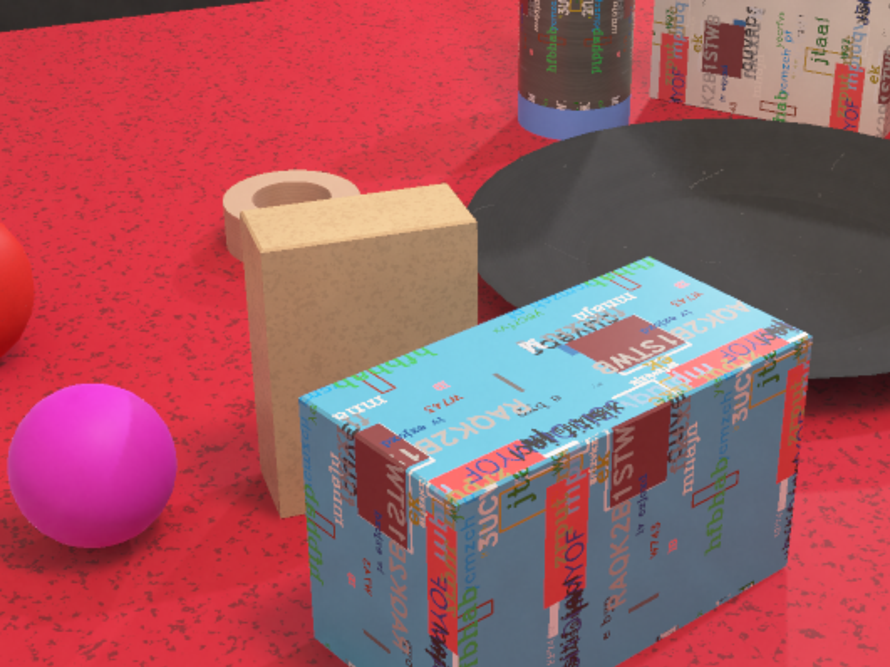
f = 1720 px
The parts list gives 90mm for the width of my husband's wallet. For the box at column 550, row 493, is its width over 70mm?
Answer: yes
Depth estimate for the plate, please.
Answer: 704mm
